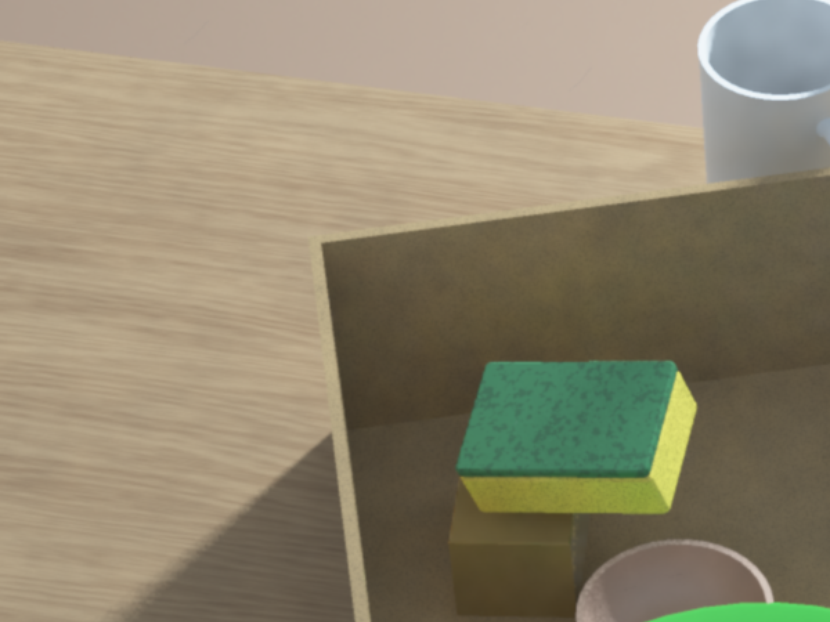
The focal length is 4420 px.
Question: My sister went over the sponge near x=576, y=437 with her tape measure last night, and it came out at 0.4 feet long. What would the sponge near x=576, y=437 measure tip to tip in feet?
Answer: 0.4 feet

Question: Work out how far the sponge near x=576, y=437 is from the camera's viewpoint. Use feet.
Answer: Around 7.9 feet

